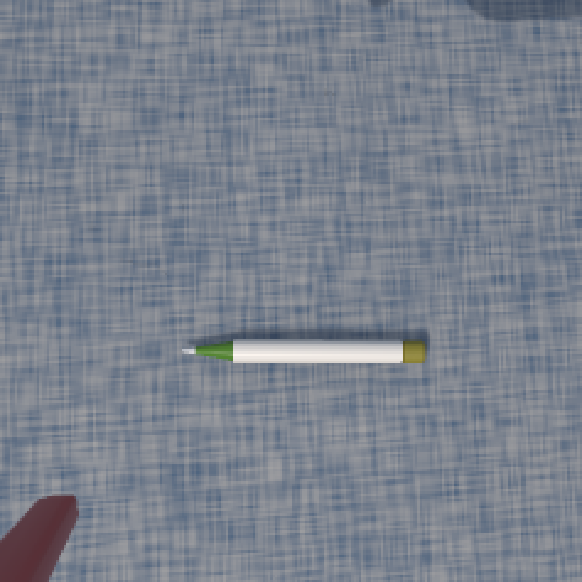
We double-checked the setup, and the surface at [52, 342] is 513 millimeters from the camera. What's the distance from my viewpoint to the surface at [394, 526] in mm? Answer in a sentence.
The depth at the surface at [394, 526] is 509 millimeters.
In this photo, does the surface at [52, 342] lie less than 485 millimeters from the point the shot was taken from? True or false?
false
